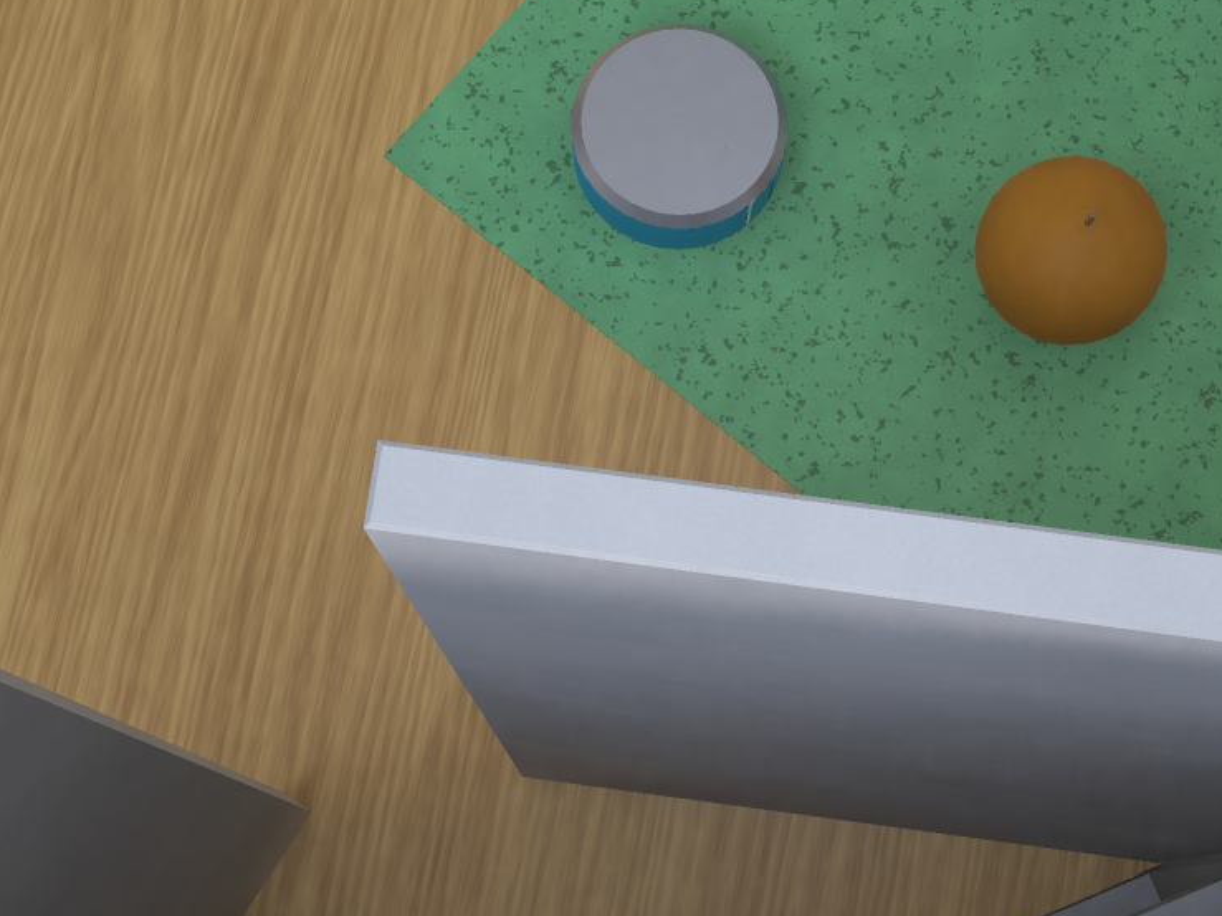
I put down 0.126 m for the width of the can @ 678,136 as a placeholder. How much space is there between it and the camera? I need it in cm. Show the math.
Real span ≈ 8.4 cm
Edges: (570, 124), (784, 148)
Span in the image = sqrt((784 - 570)^2 + (148 - 124)^2) = 215 px
Focal length ≈ 2200 px
Depth = focal length * real span / span in the image = 2200 * 8.4 / 215 = 86.0 cm
